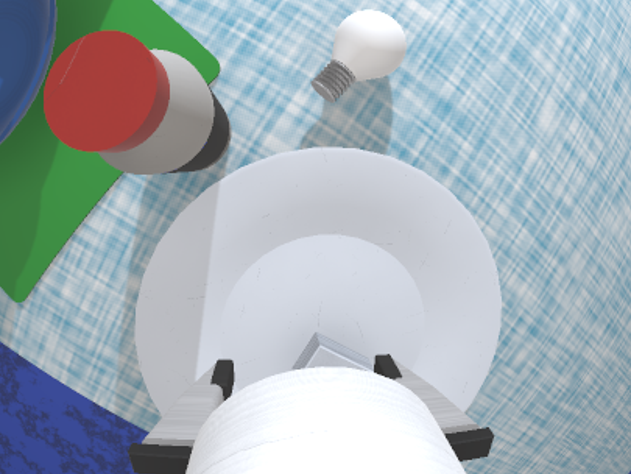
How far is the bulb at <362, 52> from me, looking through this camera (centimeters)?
I'd estimate 18 centimetres.
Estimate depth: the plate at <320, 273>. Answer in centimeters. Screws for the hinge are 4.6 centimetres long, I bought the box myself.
It's about 22.8 centimetres away.
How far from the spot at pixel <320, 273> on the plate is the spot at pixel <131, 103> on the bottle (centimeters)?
Straight line: 16.4 centimetres.
